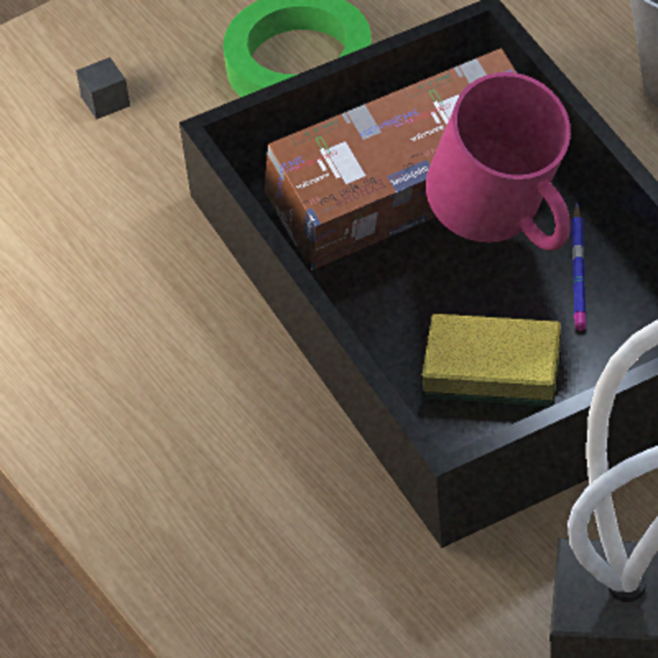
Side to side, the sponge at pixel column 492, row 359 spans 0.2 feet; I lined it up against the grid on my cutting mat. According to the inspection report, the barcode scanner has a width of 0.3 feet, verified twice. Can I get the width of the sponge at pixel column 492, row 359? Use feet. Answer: 0.2 feet
